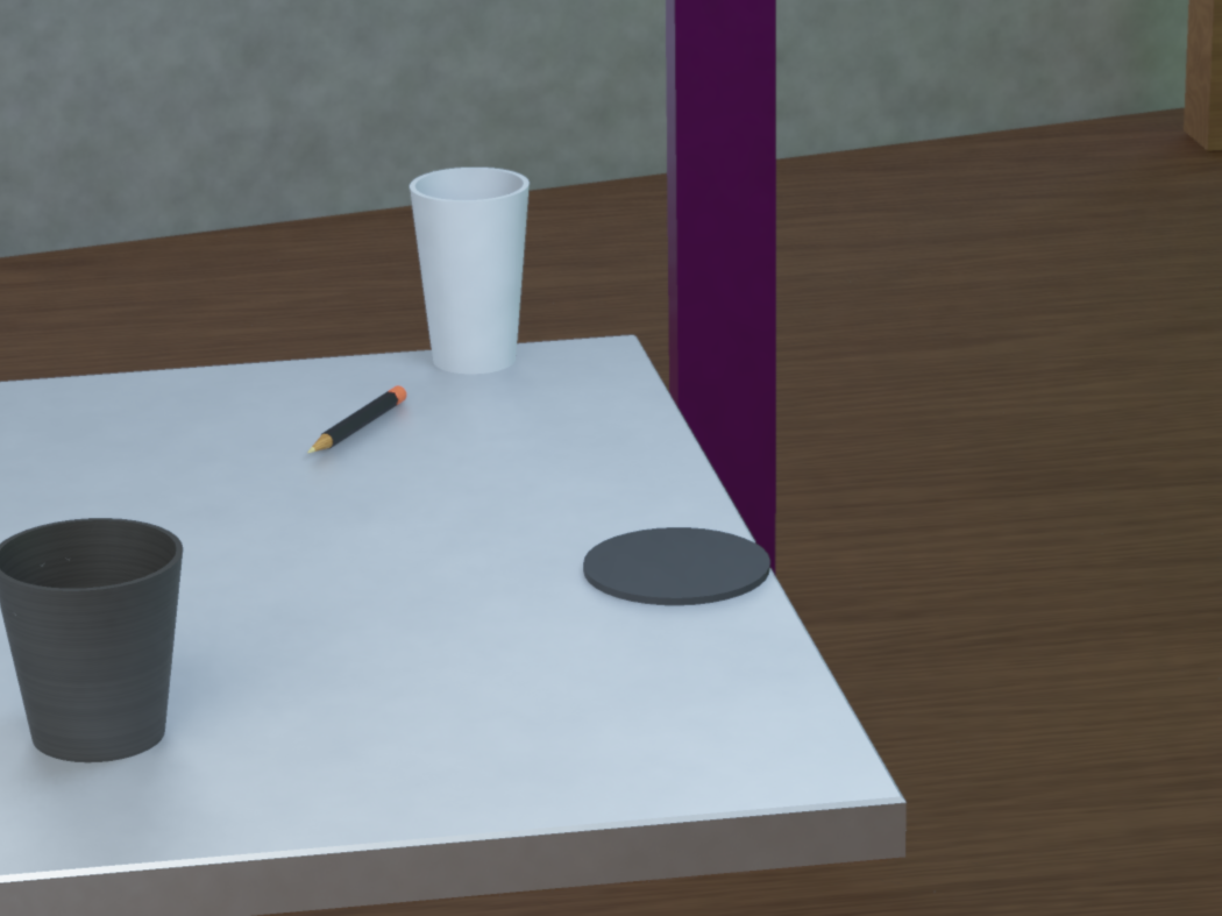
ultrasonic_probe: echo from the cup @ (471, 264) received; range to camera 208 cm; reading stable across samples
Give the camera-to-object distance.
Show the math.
Depth = 208.0 cm, as given
No estimate is needed, so the answer is 208.0 cm.
